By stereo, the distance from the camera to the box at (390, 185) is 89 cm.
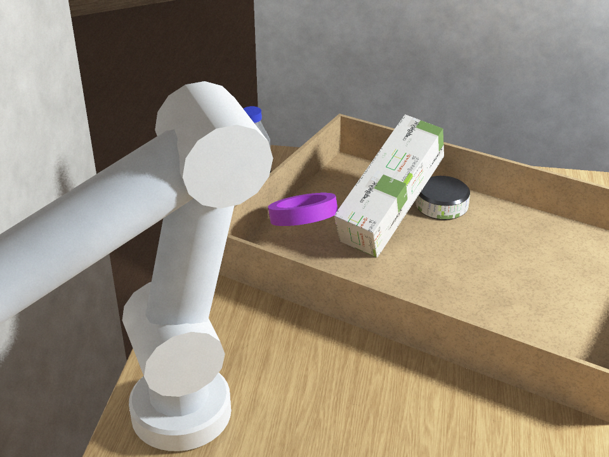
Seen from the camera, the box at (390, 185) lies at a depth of 89 cm.
